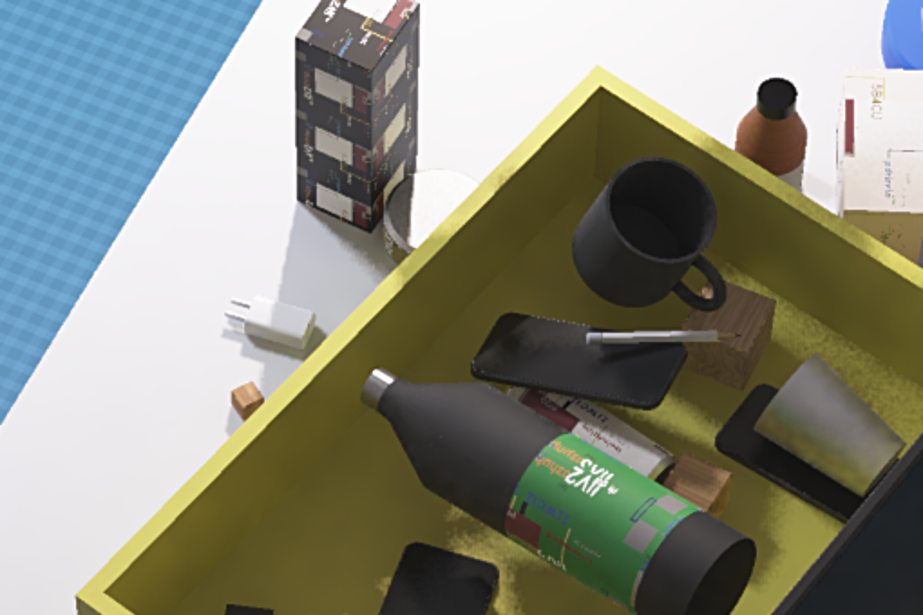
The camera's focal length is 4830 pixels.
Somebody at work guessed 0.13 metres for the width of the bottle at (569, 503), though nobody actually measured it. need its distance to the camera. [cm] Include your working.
Real size ~ 8.6 cm
Edges: (520, 544), (582, 440)
Size in pixels = sqrt((582 - 520)**2 + (544 - 440)**2) = 121 px
Distance from the camera = focal length * real size / size in pixels = 4830 * 8.6 / 121 = 343.3 cm
